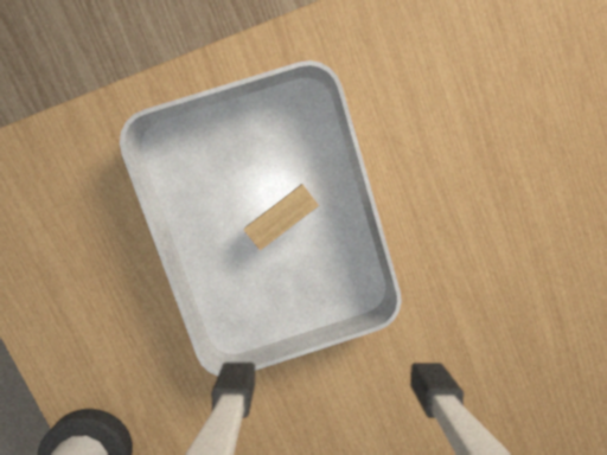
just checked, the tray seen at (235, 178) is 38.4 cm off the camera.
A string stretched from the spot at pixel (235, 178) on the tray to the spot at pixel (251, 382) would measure 30.6 cm.
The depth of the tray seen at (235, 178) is 38.4 cm.
